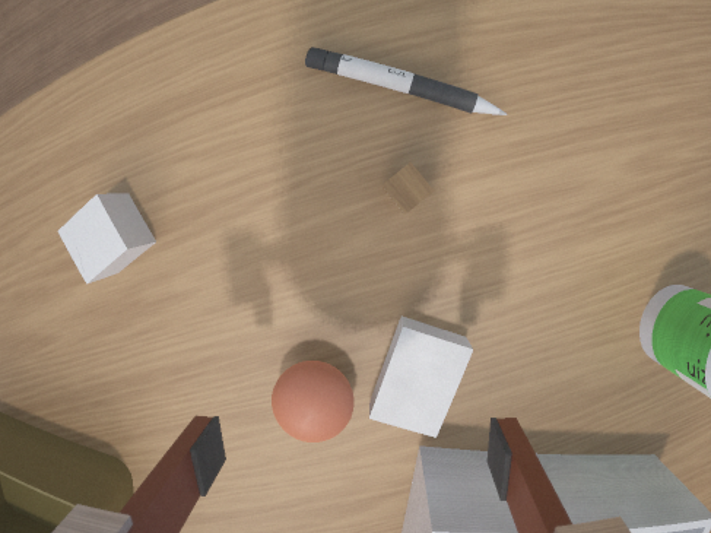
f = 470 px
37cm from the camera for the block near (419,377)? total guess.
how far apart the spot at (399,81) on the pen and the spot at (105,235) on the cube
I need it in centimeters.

The 3D distance between the spot at (399,81) on the pen and the spot at (105,235) on the cube comes to 16.6cm.

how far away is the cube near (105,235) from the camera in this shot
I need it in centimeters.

The range from the camera to the cube near (105,235) is 21.6cm.

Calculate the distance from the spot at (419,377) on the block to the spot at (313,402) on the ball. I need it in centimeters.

The distance from the spot at (419,377) on the block to the spot at (313,402) on the ball is 5.5cm.

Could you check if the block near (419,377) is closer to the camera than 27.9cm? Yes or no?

Yes

